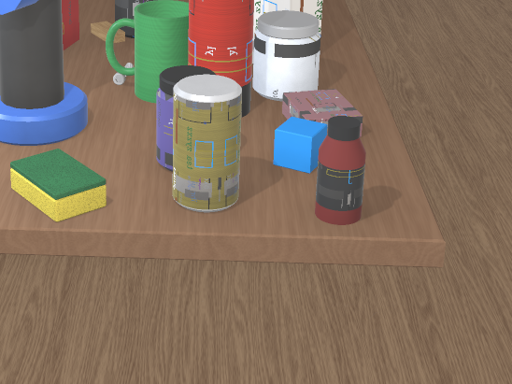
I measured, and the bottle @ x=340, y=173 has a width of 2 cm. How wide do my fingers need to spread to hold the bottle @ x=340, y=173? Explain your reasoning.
True size = 2.0 cm, as given
So the width is 2.0 cm.
